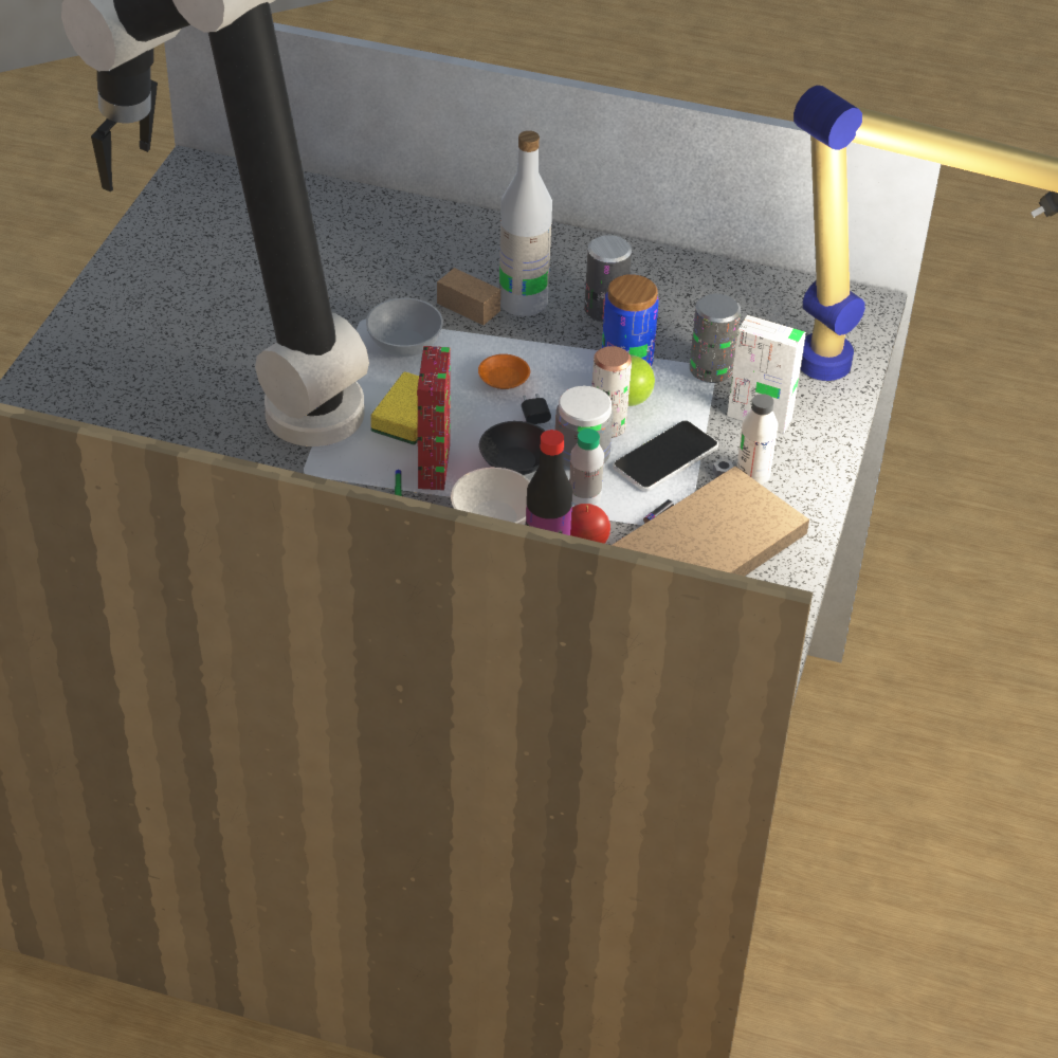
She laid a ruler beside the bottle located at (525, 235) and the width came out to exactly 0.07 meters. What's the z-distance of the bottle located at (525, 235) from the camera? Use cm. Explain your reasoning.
Actual size = 7.0 cm (your figure)
Edge pixels: (500, 222), (550, 223)
Apparent size = sqrt((550 - 500)**2 + (223 - 222)**2) = 50 px
Focal length ~ 2110 px
Distance = focal length * actual size / apparent size = 2110 * 7.0 / 50 = 295.4 cm
